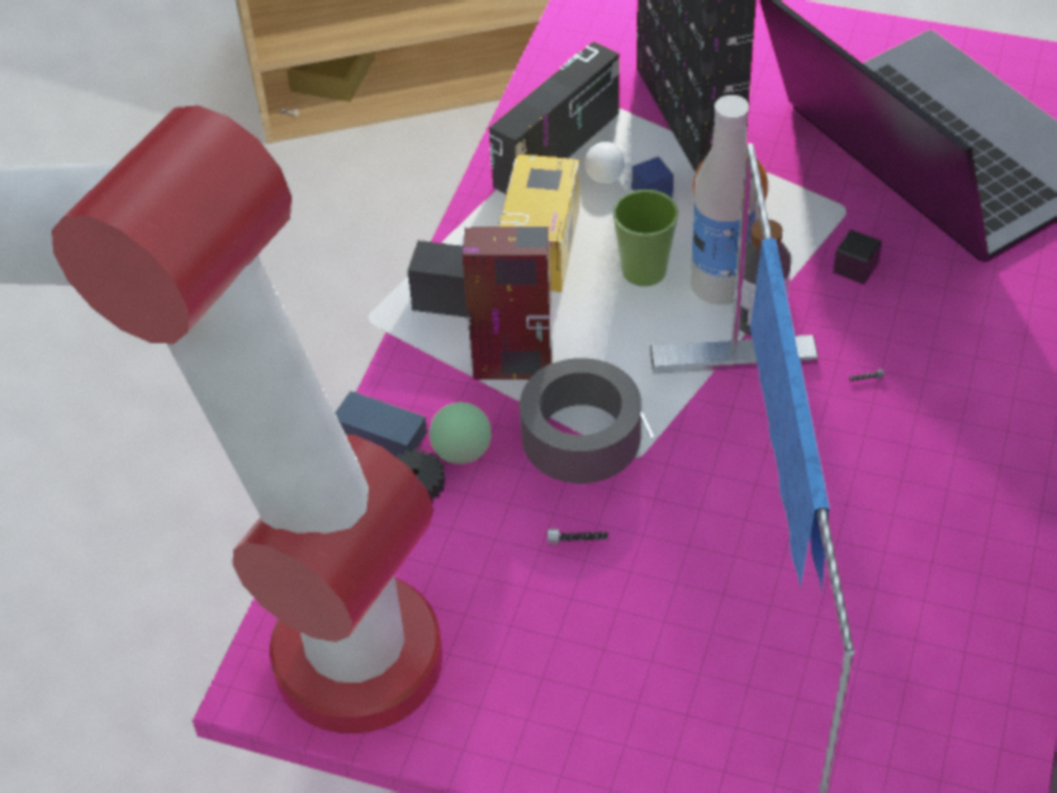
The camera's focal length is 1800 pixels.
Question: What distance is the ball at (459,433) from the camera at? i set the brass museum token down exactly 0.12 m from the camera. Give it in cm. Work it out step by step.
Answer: Real size ~ 5.4 cm
Edge pixels: (430, 433), (489, 433)
Size in pixels = 489 - 430 = 59 px
Depth = focal length * real size / size in pixels = 1800 * 5.4 / 59 = 164.7 cm
